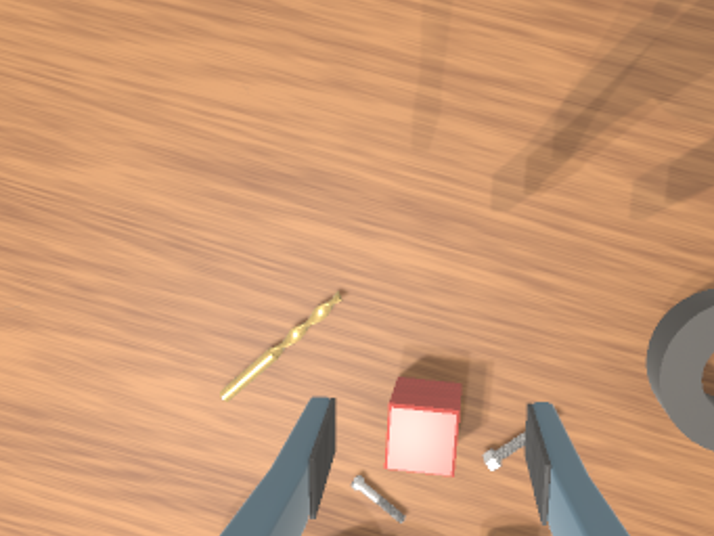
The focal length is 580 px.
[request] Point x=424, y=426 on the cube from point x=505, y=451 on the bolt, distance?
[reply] 46 mm
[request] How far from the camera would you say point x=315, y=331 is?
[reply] 268 mm
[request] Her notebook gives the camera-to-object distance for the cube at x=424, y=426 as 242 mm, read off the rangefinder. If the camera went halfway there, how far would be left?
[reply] 121 mm
